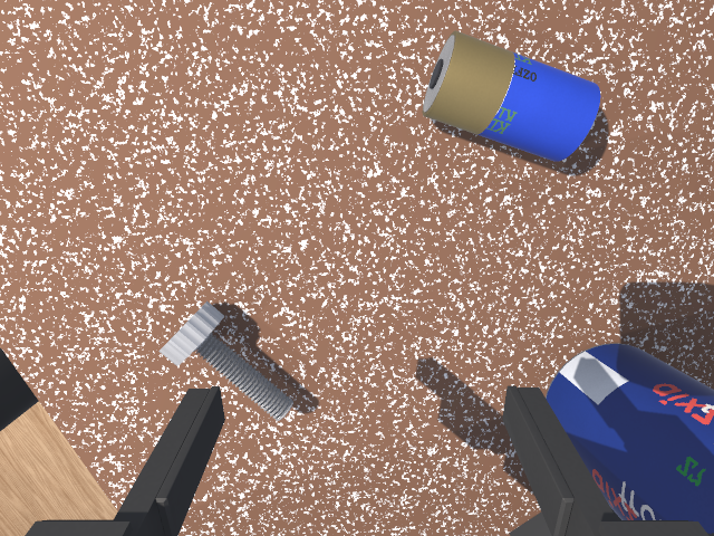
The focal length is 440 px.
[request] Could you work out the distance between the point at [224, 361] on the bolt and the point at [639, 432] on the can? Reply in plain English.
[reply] The 3D distance between the point at [224, 361] on the bolt and the point at [639, 432] on the can comes to 0.169 m.
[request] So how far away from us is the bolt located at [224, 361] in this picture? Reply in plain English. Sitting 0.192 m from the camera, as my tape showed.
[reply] The bolt located at [224, 361] is at a depth of 0.192 m.
